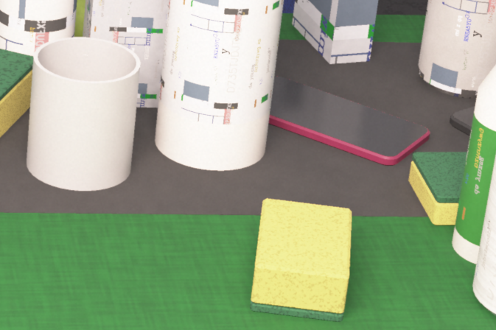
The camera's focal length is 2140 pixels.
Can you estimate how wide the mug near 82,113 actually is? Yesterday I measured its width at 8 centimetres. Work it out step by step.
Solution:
Actual size = 8.0 cm (given)
No estimate is needed, so the answer is 8.0 cm.
